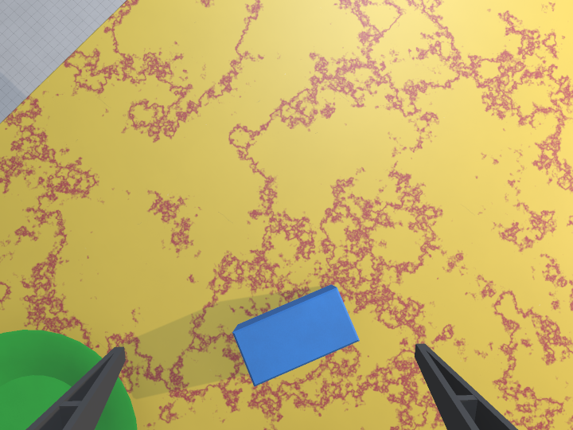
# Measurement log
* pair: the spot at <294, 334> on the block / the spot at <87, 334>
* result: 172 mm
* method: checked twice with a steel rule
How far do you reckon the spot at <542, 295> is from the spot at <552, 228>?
Going straight from the spot at <542, 295> to the spot at <552, 228> covers 56 mm.
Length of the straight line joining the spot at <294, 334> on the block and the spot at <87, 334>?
A straight line from the spot at <294, 334> on the block to the spot at <87, 334> would be 172 mm long.
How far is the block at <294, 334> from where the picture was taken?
The block at <294, 334> is at a depth of 330 mm.
